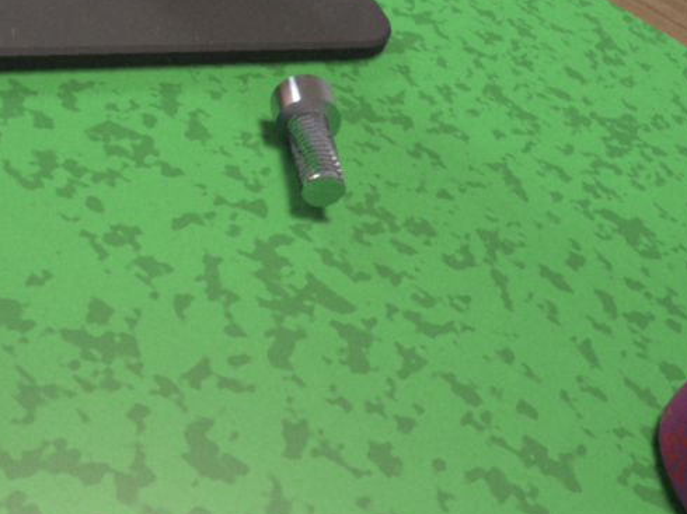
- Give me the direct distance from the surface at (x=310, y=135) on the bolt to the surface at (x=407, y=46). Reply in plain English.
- About 126 millimetres.
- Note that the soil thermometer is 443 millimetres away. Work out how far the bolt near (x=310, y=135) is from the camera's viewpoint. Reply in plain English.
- Maybe 366 millimetres.
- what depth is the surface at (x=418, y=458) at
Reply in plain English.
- 304 millimetres from the camera.
